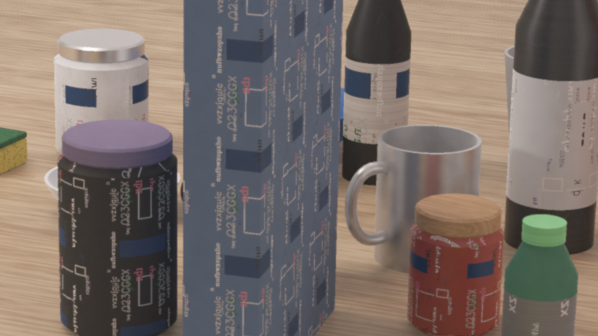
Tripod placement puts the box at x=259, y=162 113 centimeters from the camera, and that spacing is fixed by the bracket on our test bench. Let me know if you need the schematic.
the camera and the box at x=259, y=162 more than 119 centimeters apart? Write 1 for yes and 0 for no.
0
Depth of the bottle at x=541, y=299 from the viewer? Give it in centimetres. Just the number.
118
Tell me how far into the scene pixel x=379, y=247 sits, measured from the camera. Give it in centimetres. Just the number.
142
